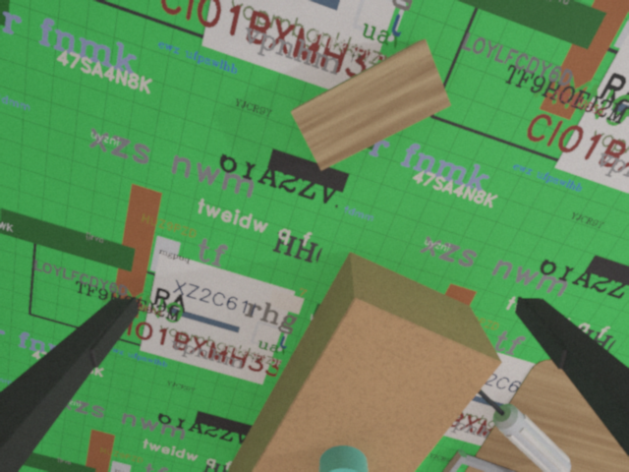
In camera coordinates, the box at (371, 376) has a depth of 21.2 centimetres.
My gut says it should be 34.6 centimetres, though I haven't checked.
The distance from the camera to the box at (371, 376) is 21.2 centimetres.
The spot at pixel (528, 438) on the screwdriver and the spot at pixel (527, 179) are 16.3 centimetres apart.
